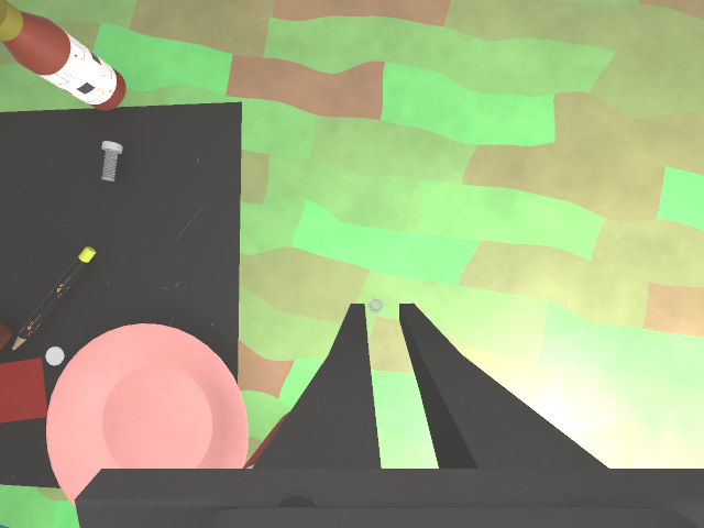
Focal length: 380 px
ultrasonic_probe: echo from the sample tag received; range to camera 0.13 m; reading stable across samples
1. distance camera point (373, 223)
Approximately 0.387 m.
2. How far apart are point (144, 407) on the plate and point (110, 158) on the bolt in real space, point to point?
Approximately 0.265 m.
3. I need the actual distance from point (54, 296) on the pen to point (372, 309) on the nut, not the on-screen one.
Approximately 0.341 m.
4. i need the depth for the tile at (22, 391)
Approximately 0.414 m.
